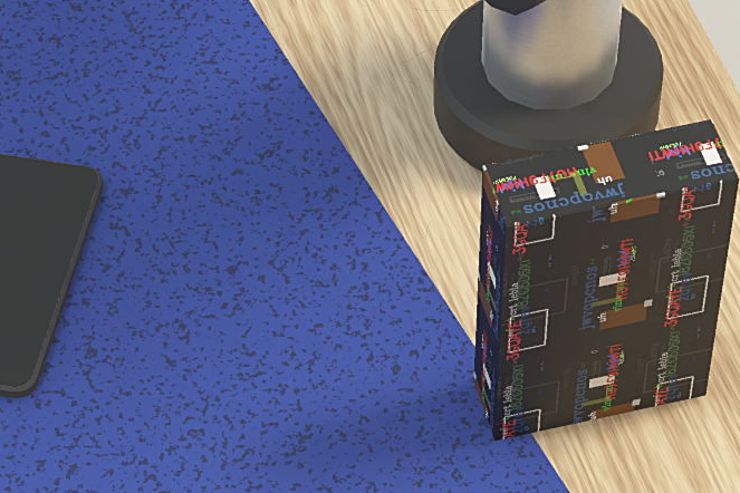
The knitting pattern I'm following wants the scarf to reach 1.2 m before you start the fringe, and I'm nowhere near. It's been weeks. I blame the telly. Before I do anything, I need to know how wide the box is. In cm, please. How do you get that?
Distance ≈ 122.3 cm
Endpoints: (477, 305), (727, 254)
Apparent span = √((727 − 477)² + (305 − 254)²) = 255 px
Focal length ≈ 2770 px
Real span = distance × apparent span / focal length = 122.3 × 255 / 2770 = 11.3 cm
